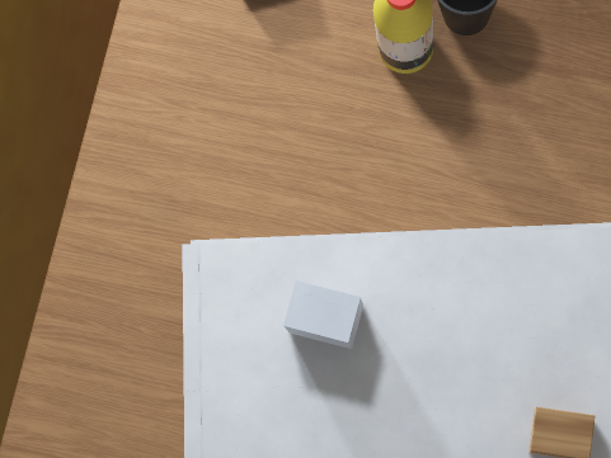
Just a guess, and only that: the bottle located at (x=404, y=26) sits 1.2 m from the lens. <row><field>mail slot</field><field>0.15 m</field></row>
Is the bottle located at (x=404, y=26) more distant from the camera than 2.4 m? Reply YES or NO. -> NO
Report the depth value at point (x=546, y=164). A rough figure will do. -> 1.6 m
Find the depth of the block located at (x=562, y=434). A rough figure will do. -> 1.3 m
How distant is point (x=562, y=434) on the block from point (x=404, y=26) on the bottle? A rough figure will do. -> 0.5 m
